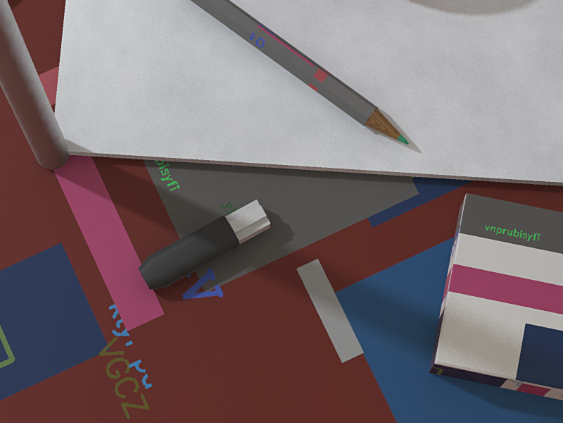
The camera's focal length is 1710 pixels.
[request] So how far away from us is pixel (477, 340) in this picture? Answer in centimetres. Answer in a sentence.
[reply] That's 66.7 cm.
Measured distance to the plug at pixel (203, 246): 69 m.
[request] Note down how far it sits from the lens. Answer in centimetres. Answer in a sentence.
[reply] It looks closer to 69 cm, so I'd double-check that 69 m.
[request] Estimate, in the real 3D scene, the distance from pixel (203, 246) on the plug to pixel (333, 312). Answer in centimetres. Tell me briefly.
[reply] Just about 6 cm.
